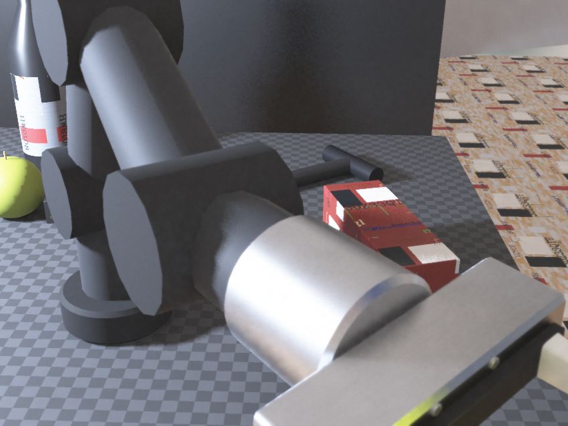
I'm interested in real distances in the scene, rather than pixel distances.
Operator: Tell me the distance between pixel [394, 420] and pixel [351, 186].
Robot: 548 millimeters
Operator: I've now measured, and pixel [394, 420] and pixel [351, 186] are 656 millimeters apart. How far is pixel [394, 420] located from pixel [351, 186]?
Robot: 656 millimeters
